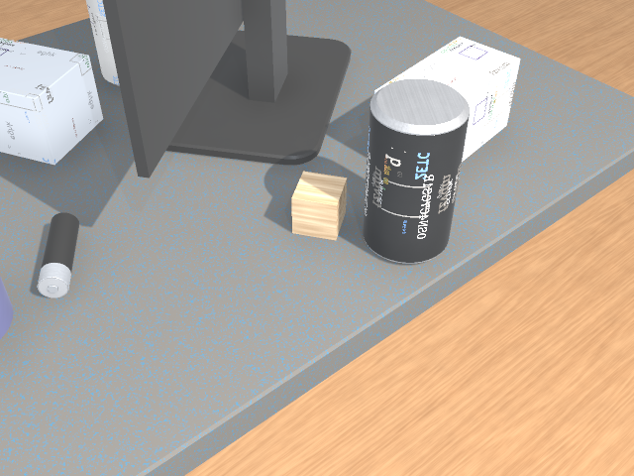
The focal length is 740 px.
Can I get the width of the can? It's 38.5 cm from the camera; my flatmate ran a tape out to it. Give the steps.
Depth ≈ 38.5 cm (given)
Edge pixels: (367, 168), (459, 173)
Span in pixels = sqrt((459 - 367)^2 + (173 - 168)^2) = 92 px
Real span = depth * span in pixels / focal length = 38.5 * 92 / 740 = 4.8 cm
